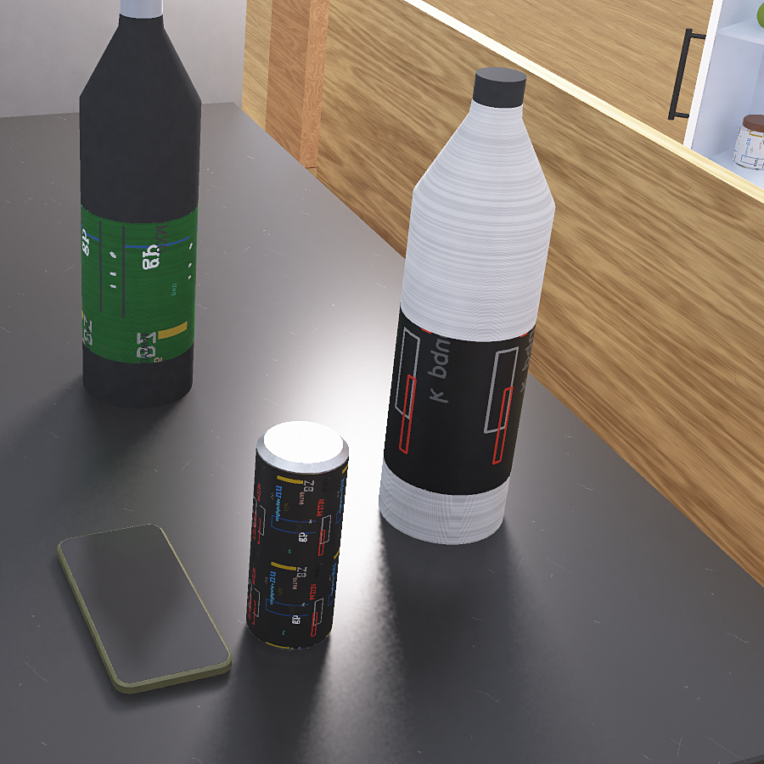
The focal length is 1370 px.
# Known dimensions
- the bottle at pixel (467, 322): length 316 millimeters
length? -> 316 millimeters
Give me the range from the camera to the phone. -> 836 millimeters
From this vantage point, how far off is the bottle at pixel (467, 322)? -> 844 millimeters
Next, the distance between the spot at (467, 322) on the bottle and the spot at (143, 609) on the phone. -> 266 millimeters
